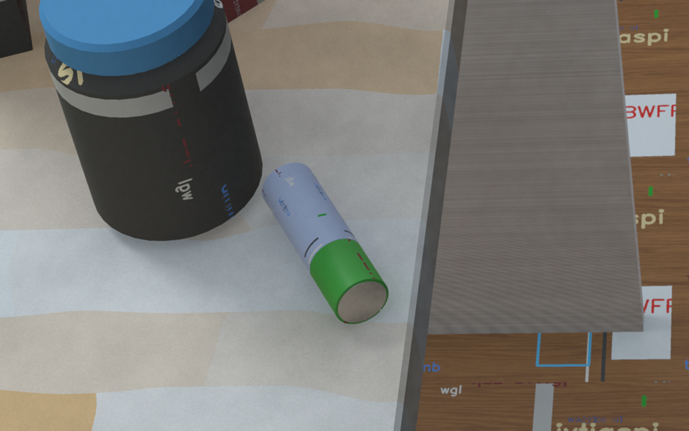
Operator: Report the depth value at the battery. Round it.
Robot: around 80 cm
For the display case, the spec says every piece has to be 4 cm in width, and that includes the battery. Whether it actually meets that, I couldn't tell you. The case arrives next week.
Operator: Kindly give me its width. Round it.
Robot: around 2 cm
